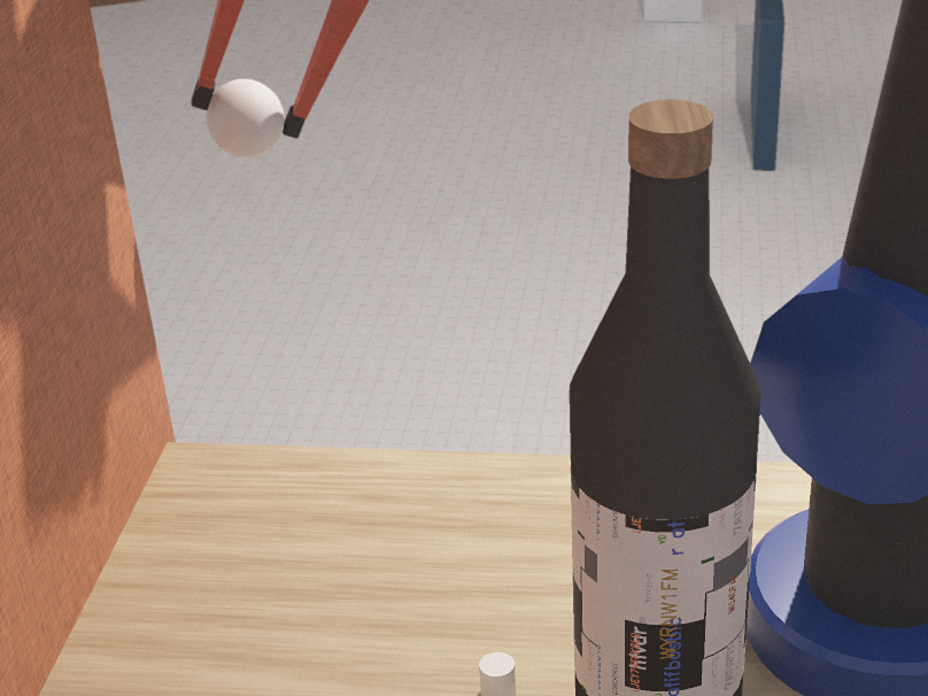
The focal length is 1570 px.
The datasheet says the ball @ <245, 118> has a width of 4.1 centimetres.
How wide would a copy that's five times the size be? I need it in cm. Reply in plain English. It works out to 20.5 cm.
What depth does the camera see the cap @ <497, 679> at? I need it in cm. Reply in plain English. Seen from the camera, the cap @ <497, 679> lies at a depth of 72.2 cm.
